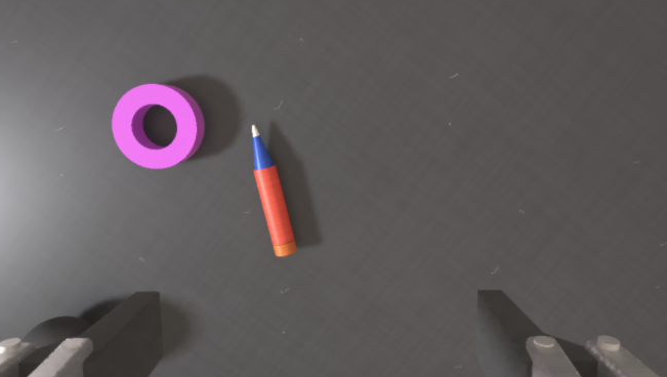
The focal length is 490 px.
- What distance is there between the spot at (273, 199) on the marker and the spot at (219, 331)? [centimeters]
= 12
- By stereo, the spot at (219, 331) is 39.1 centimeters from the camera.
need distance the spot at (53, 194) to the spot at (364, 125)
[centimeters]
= 23.8
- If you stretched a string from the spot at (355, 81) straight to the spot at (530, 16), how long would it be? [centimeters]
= 13.1
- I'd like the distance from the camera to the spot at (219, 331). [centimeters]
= 39.1
